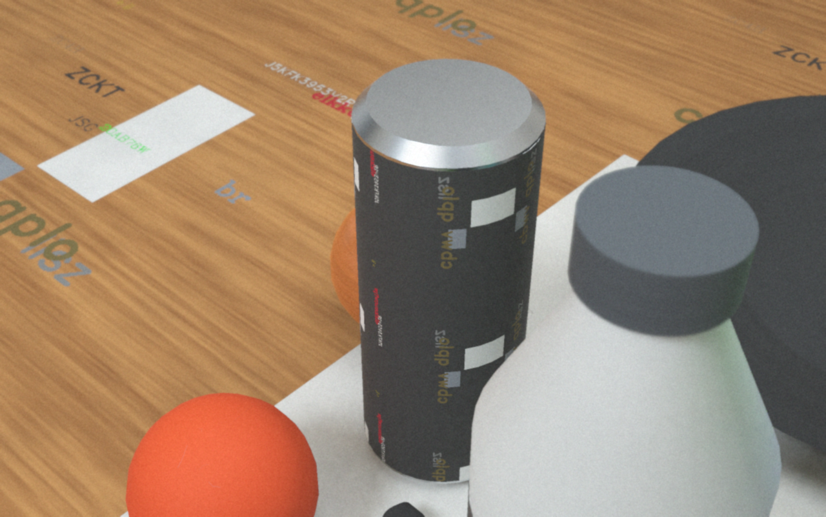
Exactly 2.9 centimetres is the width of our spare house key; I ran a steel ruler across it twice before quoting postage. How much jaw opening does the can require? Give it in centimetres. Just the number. 5.1
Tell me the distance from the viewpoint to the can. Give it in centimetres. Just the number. 29.1
